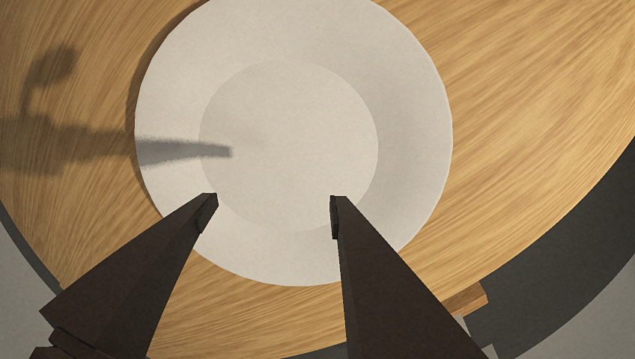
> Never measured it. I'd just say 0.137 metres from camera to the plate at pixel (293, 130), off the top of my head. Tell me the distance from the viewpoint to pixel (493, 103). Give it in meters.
0.157
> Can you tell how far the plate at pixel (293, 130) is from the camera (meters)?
0.169
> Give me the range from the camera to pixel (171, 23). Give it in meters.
0.137
